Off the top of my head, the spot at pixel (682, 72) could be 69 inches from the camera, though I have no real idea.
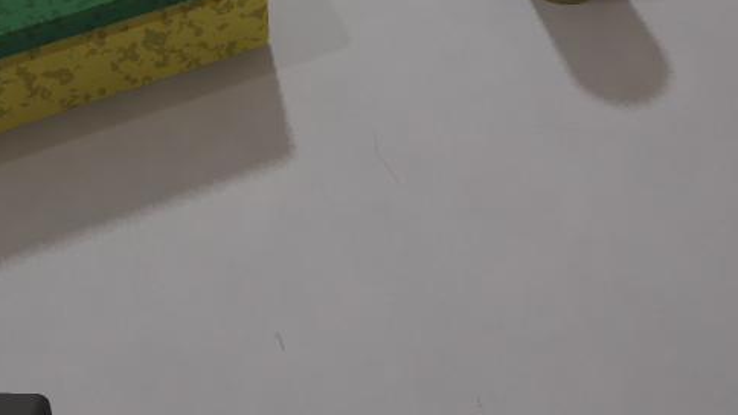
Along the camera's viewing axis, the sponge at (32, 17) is 7 inches out.
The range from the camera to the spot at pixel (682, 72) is 8 inches.
